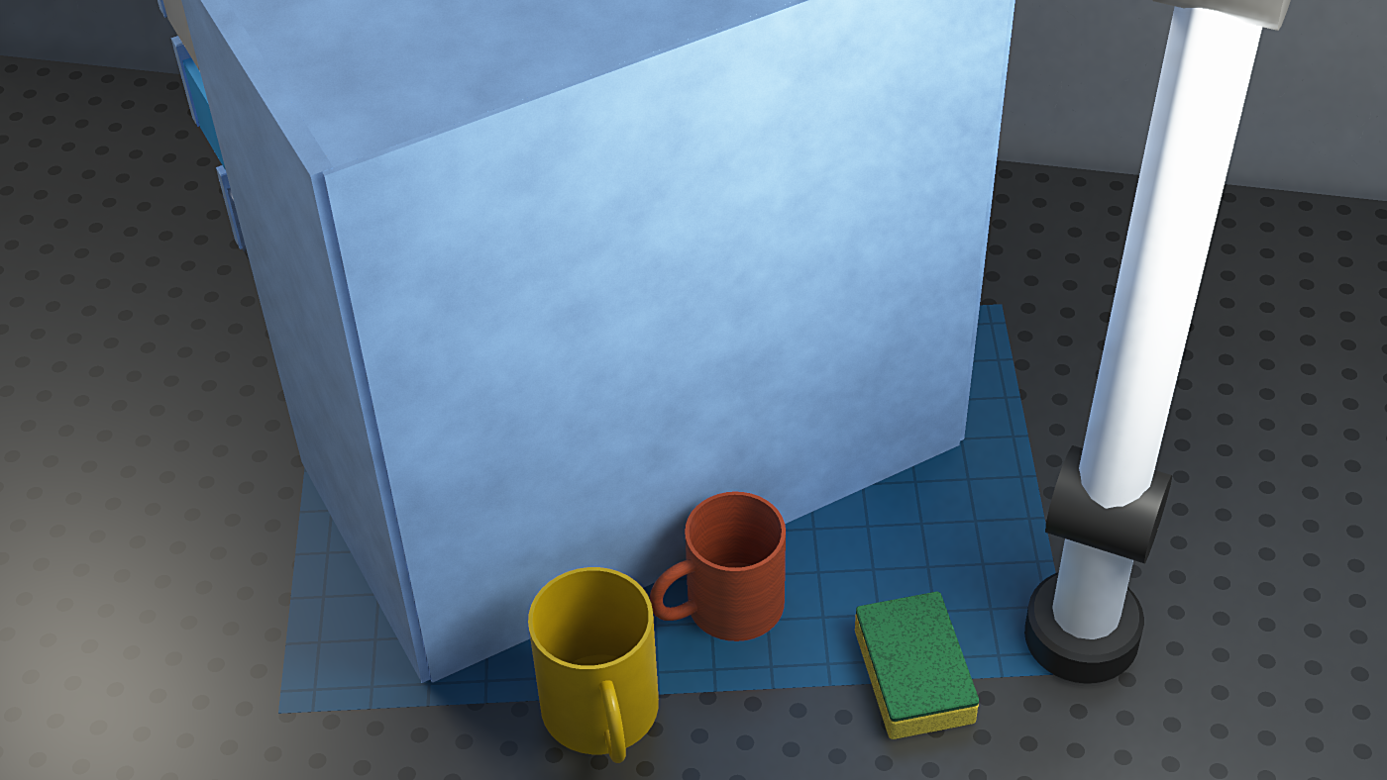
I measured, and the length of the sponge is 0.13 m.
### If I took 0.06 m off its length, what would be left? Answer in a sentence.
It works out to 0.07 m.

